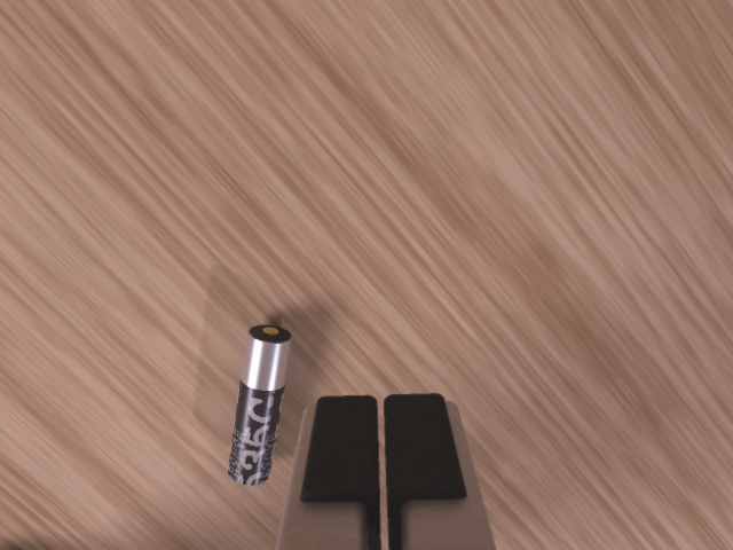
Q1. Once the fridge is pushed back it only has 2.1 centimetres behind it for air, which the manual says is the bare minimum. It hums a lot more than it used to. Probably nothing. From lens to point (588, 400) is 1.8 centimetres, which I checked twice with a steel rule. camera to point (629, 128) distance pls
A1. I'd say 22.4 centimetres.

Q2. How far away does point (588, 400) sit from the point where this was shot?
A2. About 25.5 centimetres, going by the photo. Is 1.8 centimetres a typo?

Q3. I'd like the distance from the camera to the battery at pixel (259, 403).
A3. The battery at pixel (259, 403) sits about 23.5 centimetres away.

